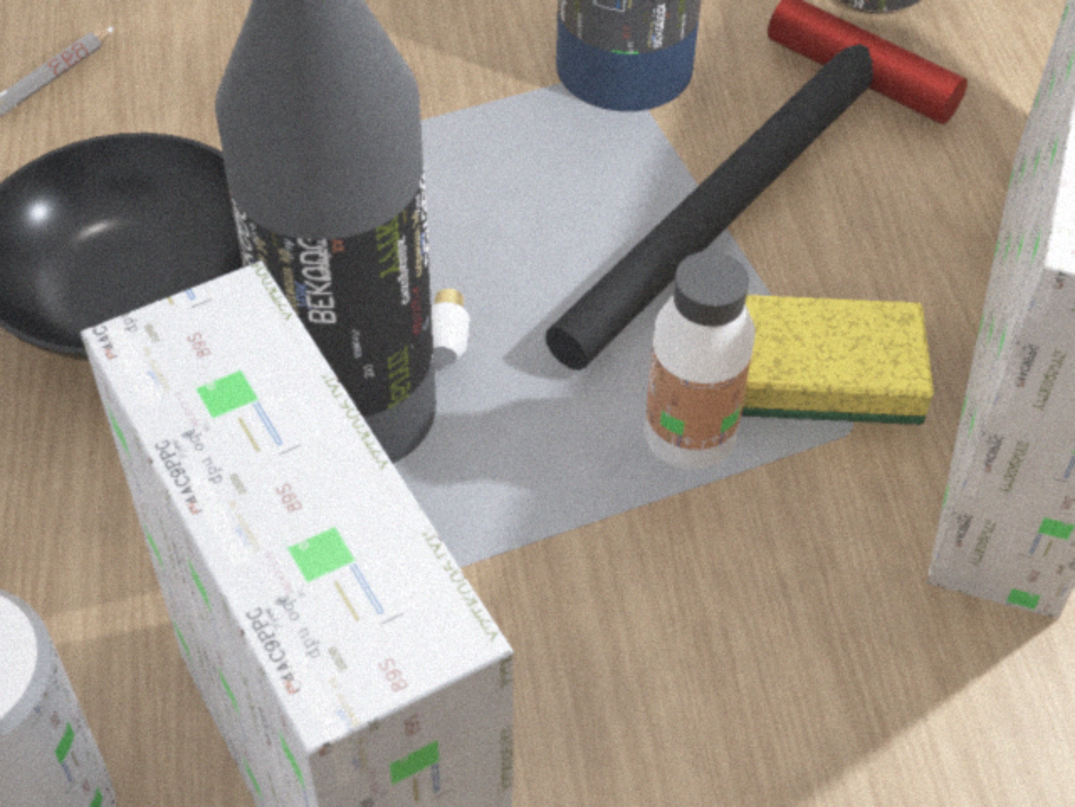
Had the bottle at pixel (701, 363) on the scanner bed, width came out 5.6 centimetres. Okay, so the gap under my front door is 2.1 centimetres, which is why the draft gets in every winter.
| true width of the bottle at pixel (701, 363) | 5.6 centimetres |
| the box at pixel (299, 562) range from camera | 65 centimetres |
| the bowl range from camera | 114.4 centimetres |
